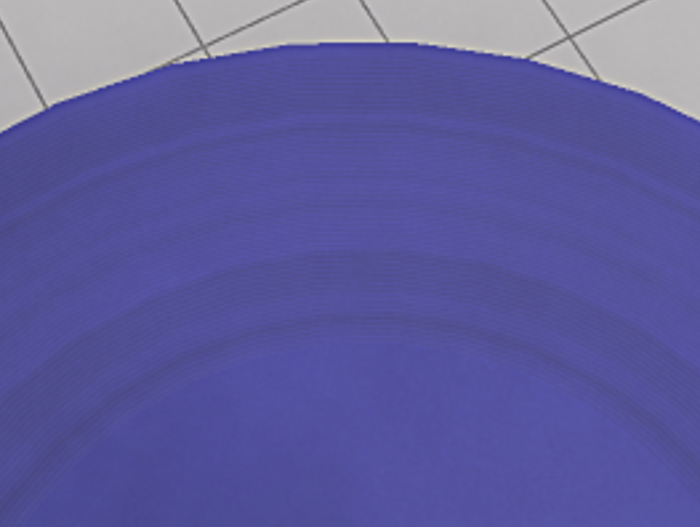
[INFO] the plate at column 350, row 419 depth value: 20 cm.
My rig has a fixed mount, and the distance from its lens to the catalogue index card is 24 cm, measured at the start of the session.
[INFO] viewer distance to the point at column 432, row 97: 21 cm.
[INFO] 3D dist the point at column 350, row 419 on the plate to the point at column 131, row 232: 5 cm.
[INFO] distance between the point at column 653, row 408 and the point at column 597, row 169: 5 cm.
